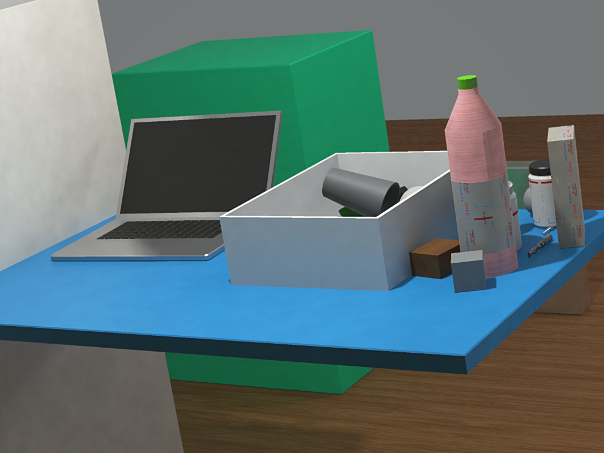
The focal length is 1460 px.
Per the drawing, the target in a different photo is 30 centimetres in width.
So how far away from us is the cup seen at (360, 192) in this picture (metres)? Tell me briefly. Around 2.37 m.
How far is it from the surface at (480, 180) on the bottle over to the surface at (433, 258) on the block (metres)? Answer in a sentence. My estimate is 0.15 m.
